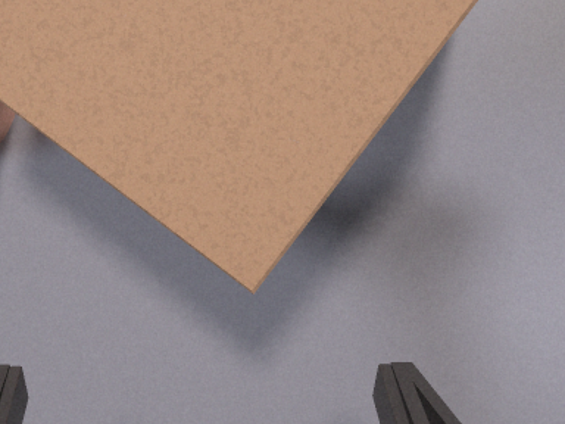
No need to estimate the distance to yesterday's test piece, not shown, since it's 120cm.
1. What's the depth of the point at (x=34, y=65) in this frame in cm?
14
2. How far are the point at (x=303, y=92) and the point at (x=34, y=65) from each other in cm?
6
